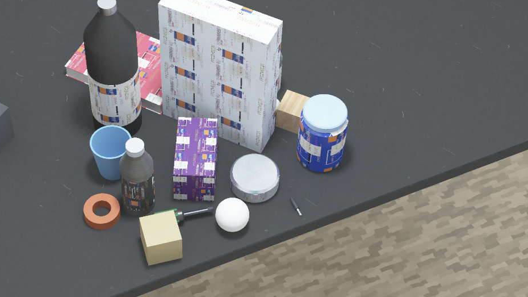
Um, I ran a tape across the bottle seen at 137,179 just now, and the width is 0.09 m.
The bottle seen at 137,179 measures 0.09 m across.
